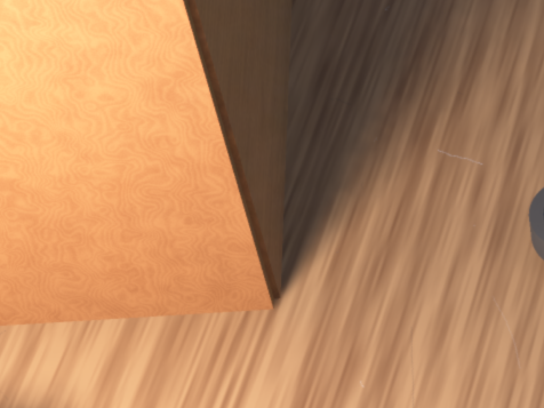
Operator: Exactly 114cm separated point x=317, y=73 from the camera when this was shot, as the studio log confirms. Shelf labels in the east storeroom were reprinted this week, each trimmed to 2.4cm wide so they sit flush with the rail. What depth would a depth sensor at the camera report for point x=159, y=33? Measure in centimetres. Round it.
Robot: 87cm.
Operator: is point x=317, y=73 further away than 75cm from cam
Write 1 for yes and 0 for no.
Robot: 1
